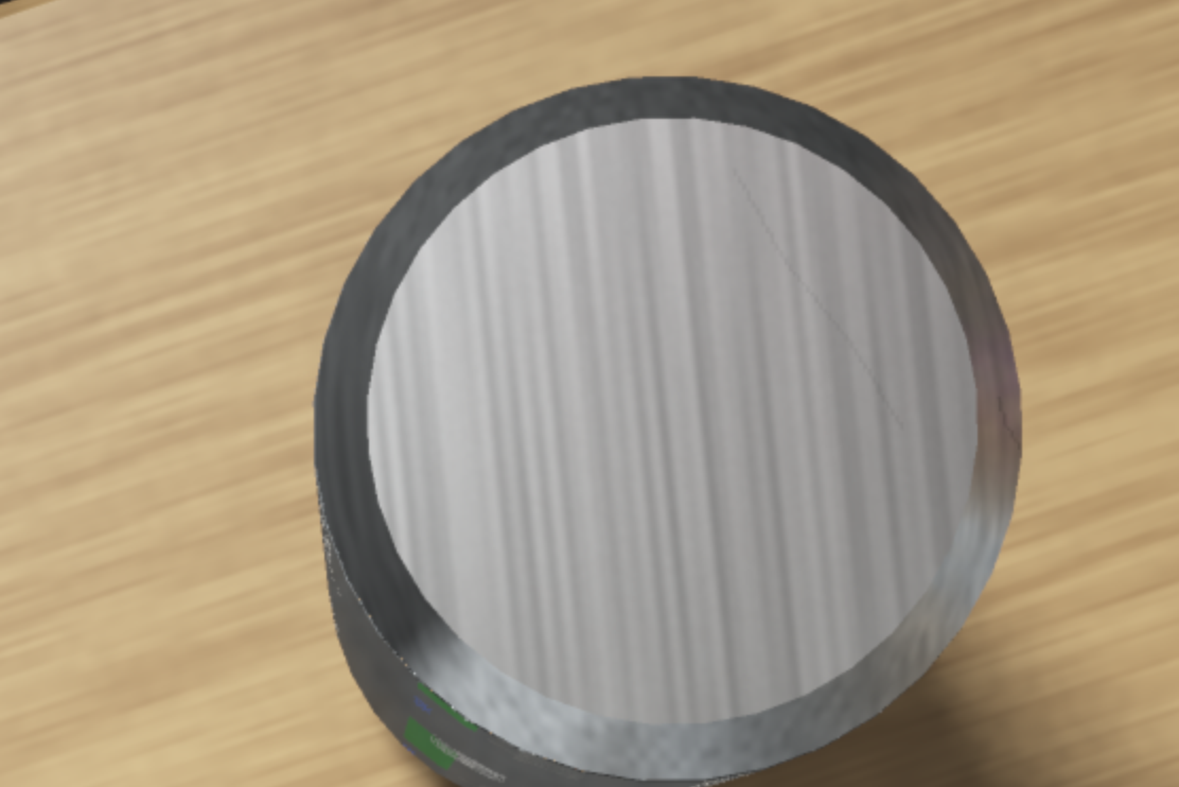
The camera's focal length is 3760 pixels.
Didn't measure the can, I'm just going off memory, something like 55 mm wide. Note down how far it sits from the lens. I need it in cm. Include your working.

True span: about 5.3 cm
Endpoints: (319, 500), (1016, 370)
Apparent span = sqrt((1016 - 319)^2 + (500 - 370)^2) = 709 px
Distance from the camera = focal length * true span / apparent span = 3760 * 5.3 / 709 = 28.1 cm
